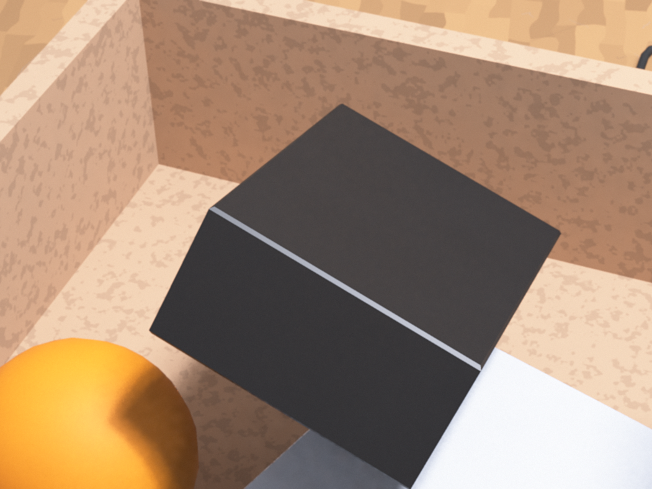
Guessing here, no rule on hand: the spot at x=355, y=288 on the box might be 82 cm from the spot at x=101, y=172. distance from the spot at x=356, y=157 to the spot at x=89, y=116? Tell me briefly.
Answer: Looks like 12.3 cm.
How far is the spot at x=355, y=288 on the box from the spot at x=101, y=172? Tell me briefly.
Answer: Looks like 19.4 cm.
